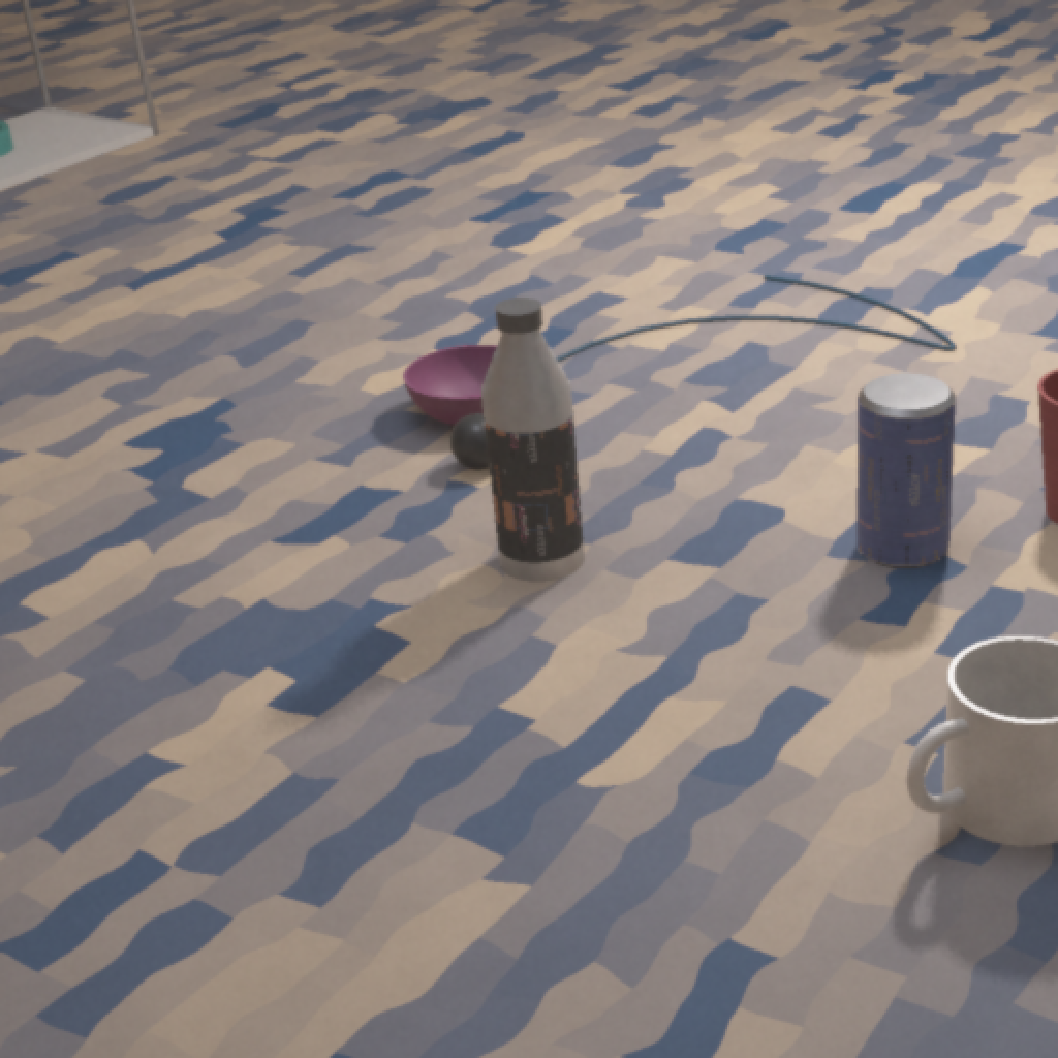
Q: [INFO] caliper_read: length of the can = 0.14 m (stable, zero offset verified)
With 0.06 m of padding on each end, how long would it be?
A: 0.26 m
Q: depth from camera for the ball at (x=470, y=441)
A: 1.46 m
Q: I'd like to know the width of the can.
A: 0.067 m
